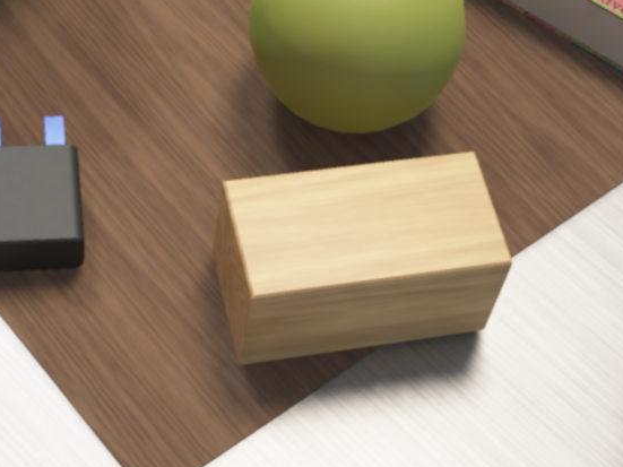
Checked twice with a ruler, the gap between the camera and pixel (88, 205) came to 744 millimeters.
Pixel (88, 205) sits 744 millimeters from the camera.
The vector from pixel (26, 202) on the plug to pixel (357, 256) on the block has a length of 144 millimeters.
